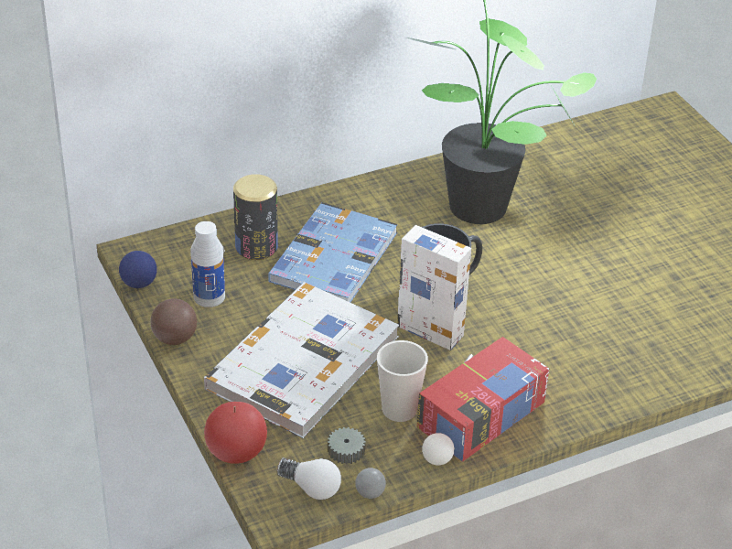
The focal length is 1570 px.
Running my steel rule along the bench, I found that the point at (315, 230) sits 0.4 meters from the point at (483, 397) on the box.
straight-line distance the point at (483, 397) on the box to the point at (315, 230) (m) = 0.4
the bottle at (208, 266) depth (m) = 1.9
